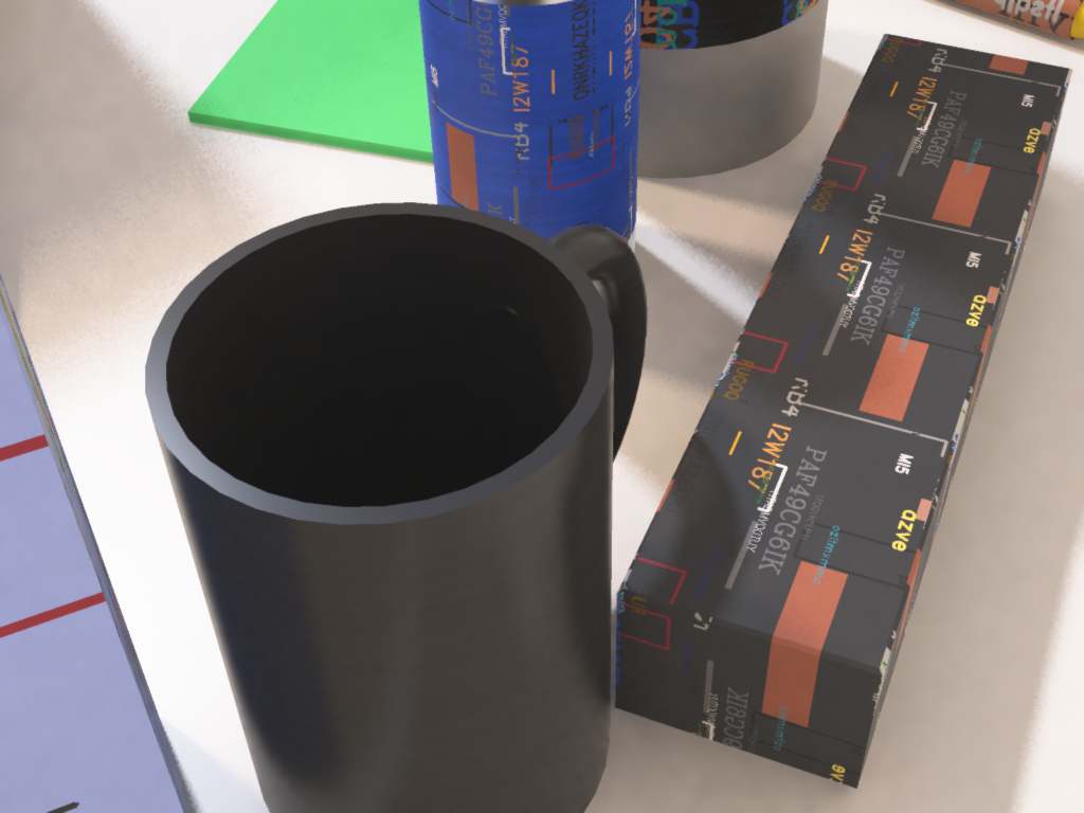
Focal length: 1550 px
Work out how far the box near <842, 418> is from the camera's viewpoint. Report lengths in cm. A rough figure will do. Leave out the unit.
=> 30
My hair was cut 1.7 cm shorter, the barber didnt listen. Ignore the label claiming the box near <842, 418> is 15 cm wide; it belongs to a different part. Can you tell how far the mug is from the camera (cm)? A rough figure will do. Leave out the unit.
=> 28
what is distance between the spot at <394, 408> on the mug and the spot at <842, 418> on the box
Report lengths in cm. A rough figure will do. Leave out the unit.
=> 9
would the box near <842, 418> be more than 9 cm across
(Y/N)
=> N.
